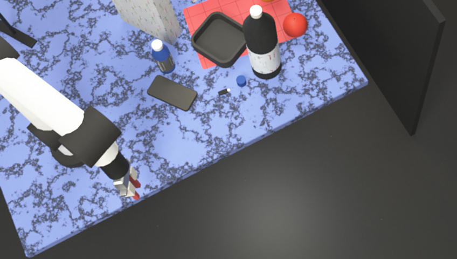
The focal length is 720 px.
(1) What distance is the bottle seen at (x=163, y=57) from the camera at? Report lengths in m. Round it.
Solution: 2.1 metres.
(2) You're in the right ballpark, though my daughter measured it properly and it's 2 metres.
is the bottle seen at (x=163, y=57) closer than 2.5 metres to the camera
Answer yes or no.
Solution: Yes.
